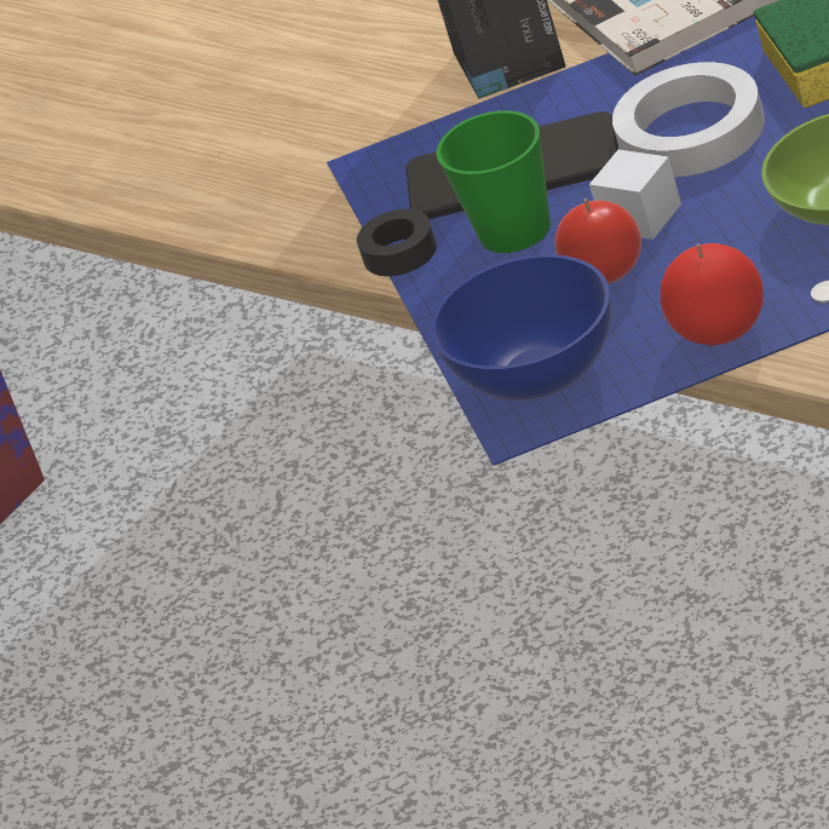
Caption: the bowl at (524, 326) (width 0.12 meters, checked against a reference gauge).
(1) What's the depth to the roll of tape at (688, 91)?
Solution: 3.3 meters from the camera.
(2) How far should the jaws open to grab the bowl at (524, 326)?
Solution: From what you told me, 0.12 meters.
